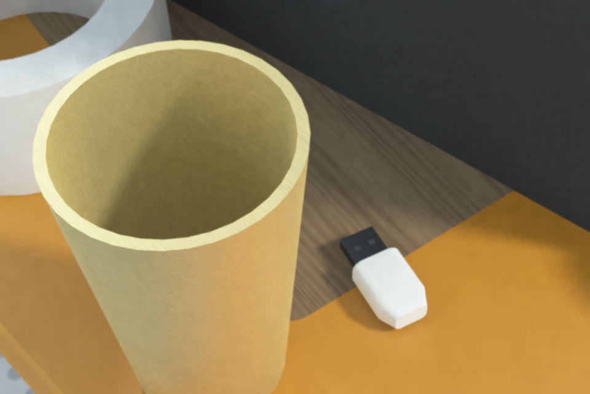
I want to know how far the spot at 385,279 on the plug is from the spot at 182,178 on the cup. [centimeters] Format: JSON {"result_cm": 7.4}
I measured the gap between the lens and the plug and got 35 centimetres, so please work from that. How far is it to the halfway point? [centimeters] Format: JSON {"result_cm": 17.5}
